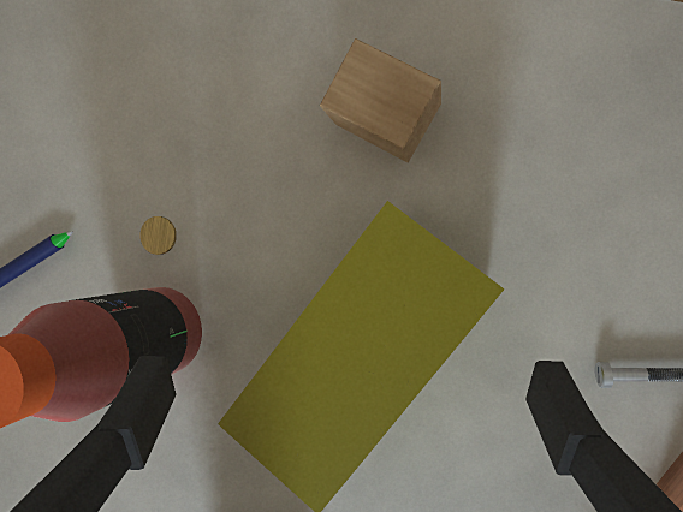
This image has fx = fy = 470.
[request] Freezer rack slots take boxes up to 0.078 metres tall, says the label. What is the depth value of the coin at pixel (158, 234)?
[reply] 0.253 metres
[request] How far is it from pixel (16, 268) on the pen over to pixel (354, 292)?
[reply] 0.208 metres
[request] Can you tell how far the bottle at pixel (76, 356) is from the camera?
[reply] 0.174 metres
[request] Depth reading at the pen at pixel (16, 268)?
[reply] 0.264 metres
